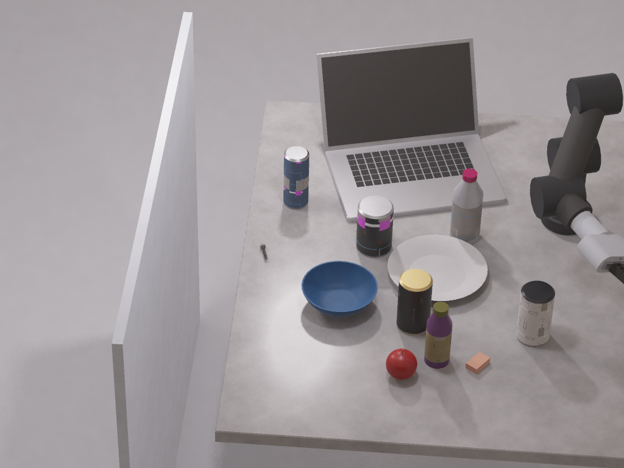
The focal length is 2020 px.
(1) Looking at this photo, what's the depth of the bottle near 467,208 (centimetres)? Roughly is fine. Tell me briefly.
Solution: That's 414 cm.
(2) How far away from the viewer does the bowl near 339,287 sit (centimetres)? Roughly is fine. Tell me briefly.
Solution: Depth: 410 cm.
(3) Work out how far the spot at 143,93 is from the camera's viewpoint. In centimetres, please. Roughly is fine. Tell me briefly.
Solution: Depth: 578 cm.
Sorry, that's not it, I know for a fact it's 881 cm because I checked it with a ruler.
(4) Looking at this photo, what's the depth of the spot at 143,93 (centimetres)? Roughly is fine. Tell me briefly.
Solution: It's 881 cm away.
